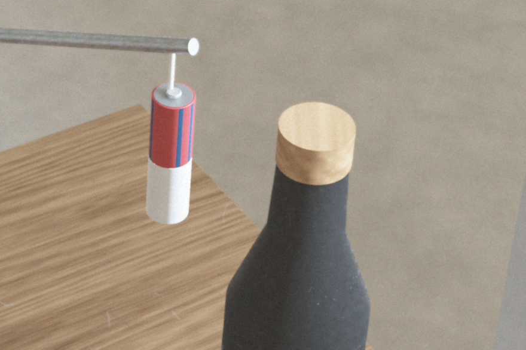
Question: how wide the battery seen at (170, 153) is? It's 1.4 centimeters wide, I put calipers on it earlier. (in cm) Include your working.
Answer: Actual size: about 1.4 cm (from the question)
No estimate is needed, so the answer is 1.4 cm.
